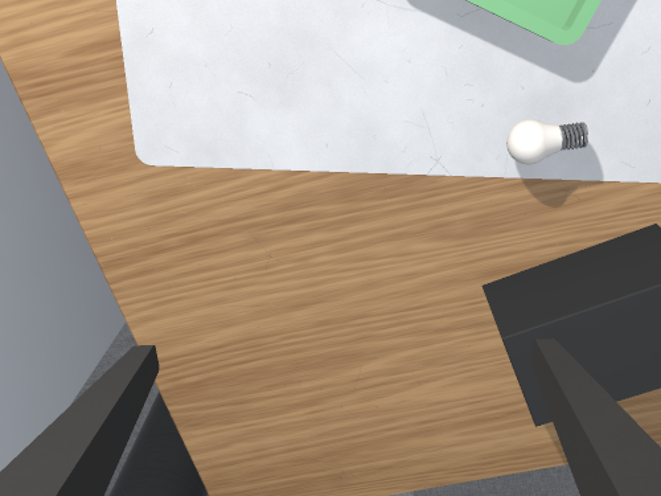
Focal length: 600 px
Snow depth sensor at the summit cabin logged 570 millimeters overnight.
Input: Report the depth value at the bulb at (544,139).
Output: 304 millimeters
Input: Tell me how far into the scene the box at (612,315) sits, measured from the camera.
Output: 304 millimeters
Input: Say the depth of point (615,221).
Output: 345 millimeters
